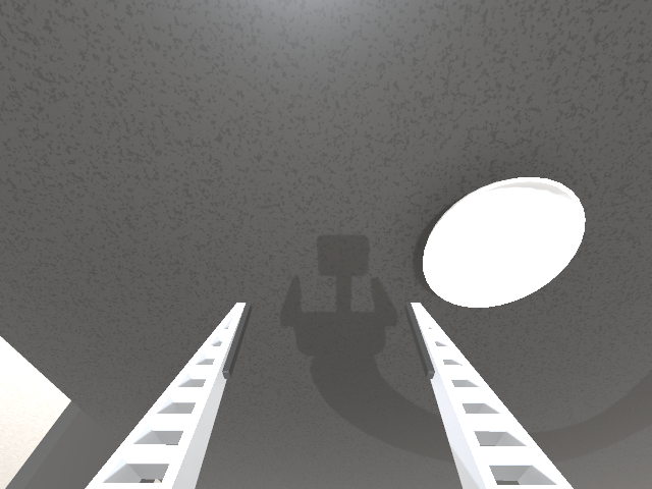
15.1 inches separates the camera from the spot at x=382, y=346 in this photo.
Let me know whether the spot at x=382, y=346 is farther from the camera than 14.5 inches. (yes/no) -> Yes
